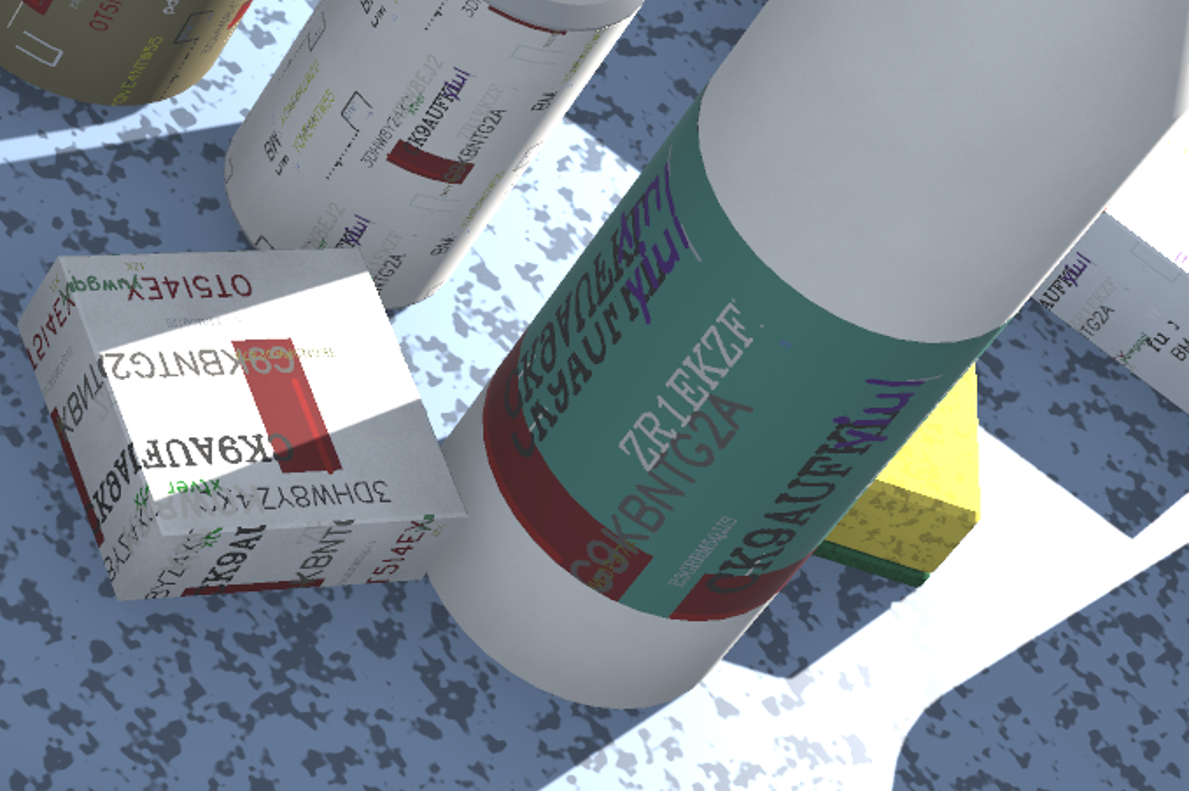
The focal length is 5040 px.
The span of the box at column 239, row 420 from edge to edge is 0.09 metres.
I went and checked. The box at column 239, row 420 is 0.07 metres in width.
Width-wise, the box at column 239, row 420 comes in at 0.07 metres.
